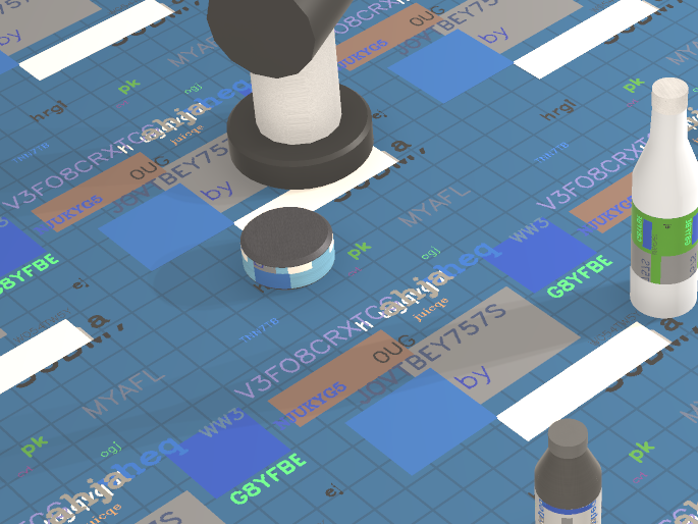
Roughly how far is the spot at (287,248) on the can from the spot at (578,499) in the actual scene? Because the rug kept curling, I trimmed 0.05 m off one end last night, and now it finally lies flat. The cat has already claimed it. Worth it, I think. 0.45 m
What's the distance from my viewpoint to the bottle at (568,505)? 1.7 m
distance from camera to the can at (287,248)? 2.03 m
